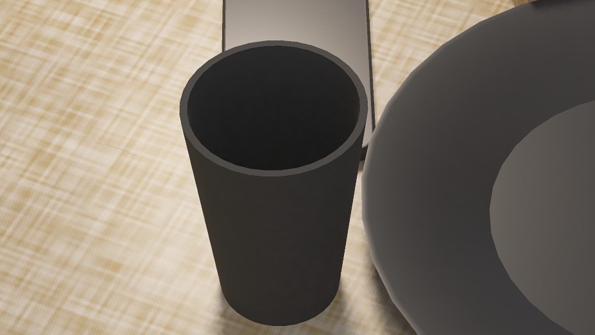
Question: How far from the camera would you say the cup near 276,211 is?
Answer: 28.5 inches

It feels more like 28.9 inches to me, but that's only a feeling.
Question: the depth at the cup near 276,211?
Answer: 28.5 inches

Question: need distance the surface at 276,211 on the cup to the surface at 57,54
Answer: 8.5 inches

